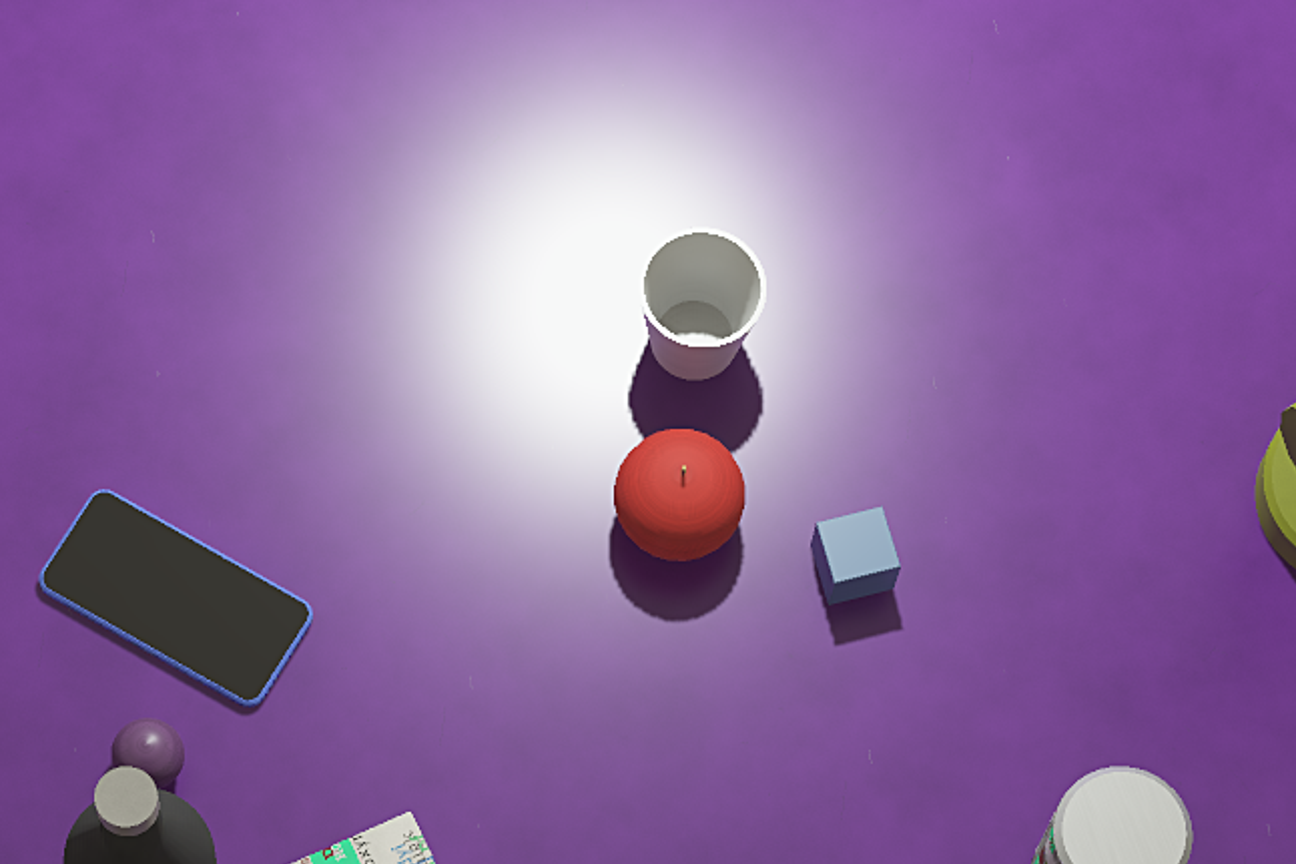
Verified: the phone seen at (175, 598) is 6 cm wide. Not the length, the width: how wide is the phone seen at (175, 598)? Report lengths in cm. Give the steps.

Actual span ≈ 6.0 cm (as stated)
There's nothing to calculate: the width is 6.0 cm.
